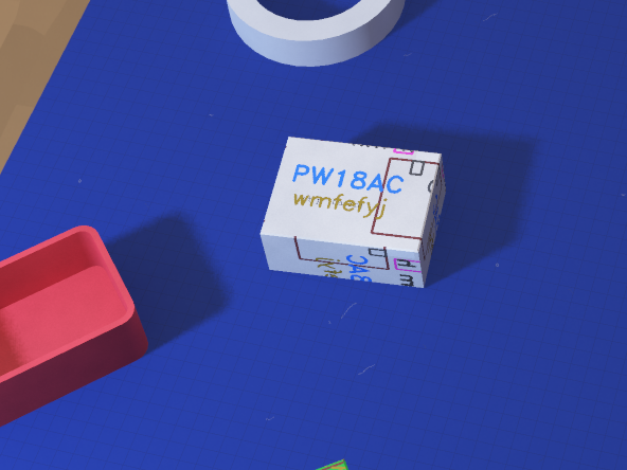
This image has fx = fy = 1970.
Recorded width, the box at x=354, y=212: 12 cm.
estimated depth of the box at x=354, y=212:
140 cm
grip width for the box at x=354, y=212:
12 cm
